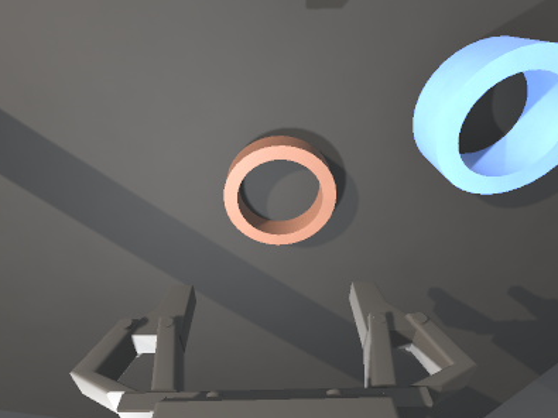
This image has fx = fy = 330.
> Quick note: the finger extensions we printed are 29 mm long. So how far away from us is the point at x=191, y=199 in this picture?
321 mm
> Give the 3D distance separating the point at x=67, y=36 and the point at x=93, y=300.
280 mm
